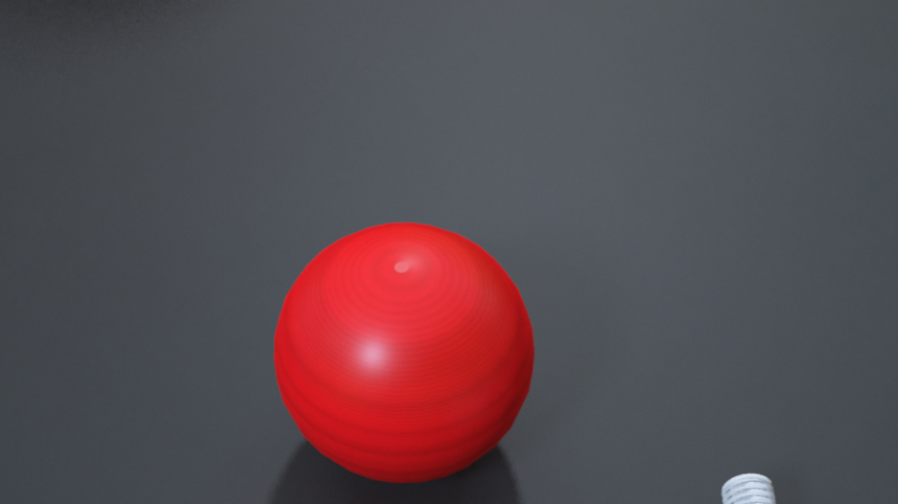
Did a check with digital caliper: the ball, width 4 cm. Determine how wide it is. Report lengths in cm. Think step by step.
Physical span ≈ 4.0 cm, as given
Answer: 4.0 cm
